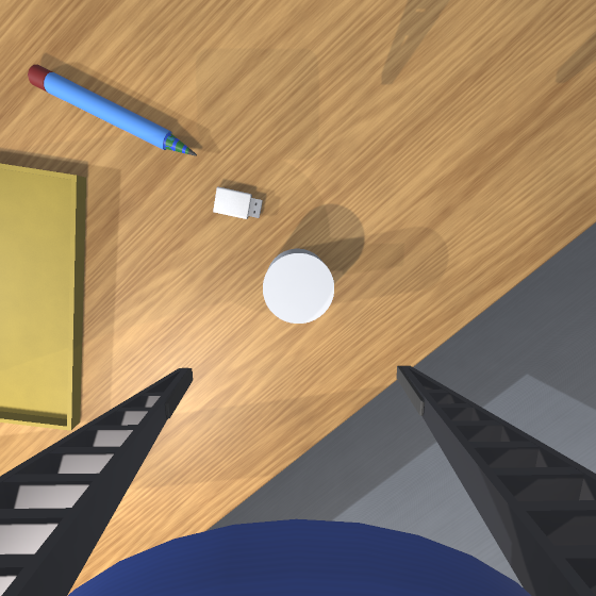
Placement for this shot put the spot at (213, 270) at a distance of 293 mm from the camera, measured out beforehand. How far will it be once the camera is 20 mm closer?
273 mm

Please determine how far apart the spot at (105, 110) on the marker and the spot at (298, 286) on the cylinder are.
186 mm

